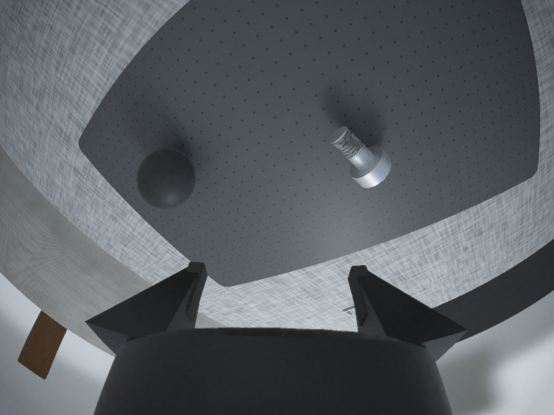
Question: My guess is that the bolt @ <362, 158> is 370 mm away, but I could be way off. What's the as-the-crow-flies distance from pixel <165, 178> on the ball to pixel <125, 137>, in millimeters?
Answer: Measured in 3D, the distance from pixel <165, 178> on the ball to pixel <125, 137> is 82 mm.

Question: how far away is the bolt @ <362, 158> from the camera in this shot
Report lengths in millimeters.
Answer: The distance from the camera to the bolt @ <362, 158> is 150 mm.

